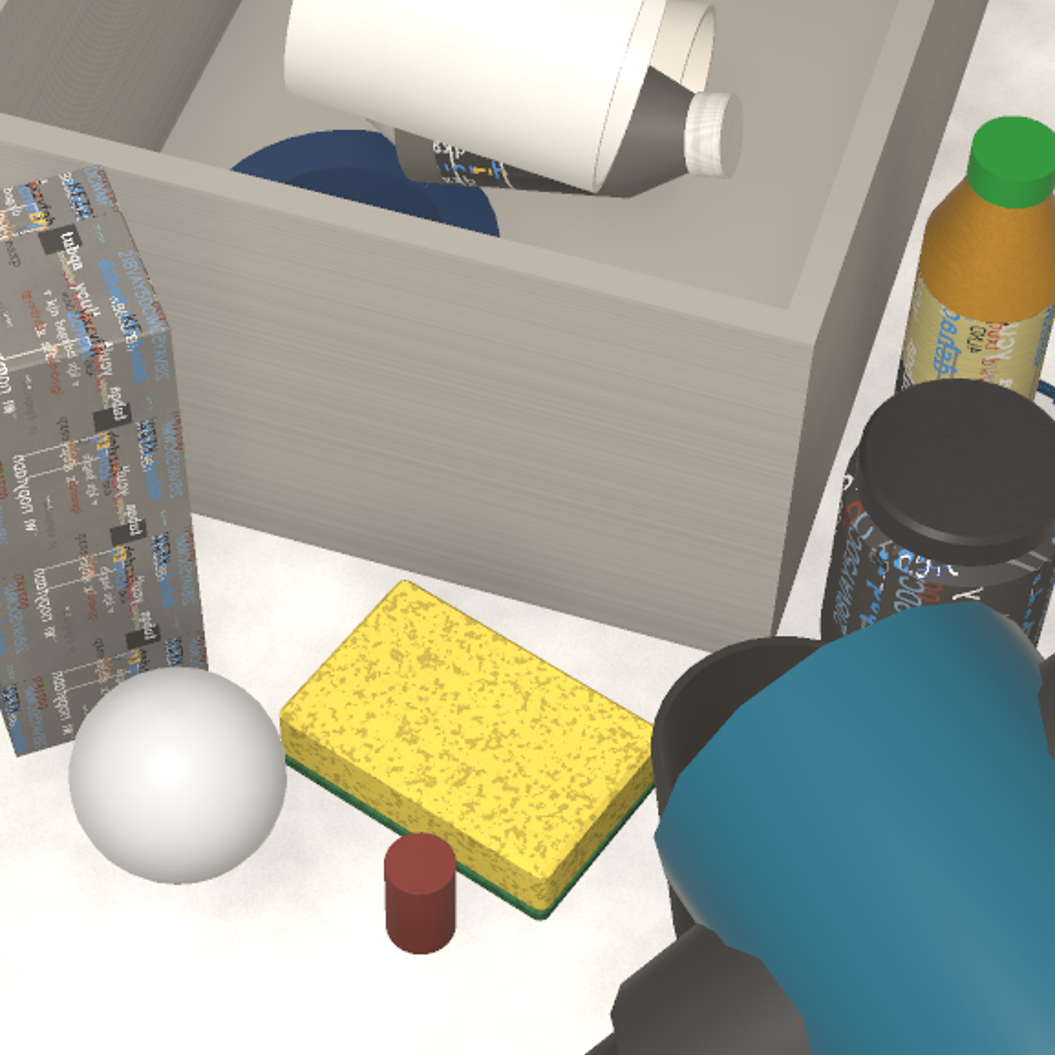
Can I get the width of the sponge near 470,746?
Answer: About 7.4 centimetres.
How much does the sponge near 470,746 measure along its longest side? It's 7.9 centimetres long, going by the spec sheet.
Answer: 7.9 centimetres.
